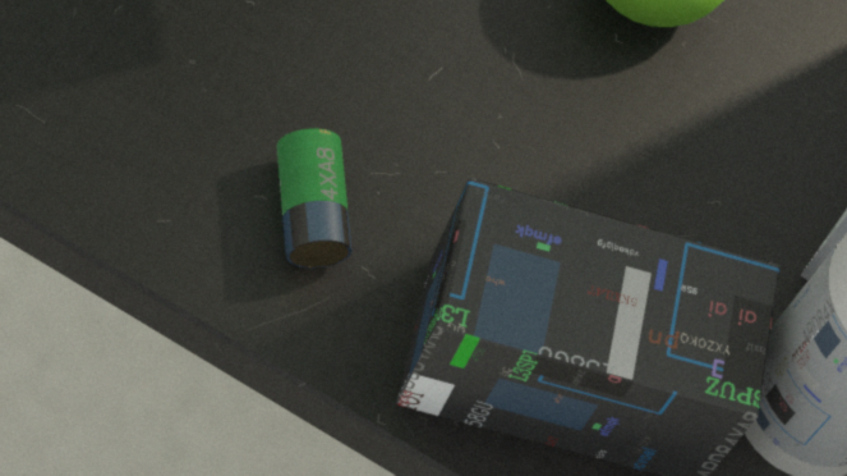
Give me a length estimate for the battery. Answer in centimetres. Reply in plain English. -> Around 5.5 cm, longest side.
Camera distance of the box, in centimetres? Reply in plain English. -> The box sits about 91.8 cm away.
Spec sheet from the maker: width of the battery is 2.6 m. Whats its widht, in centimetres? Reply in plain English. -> About 2.6 cm, going by the photo. Is 2.6 m a typo?
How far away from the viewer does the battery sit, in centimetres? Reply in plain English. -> Maybe 97.2 cm.
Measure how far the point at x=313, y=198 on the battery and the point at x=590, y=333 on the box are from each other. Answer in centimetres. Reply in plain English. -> Roughly 13.1 cm in a straight line.
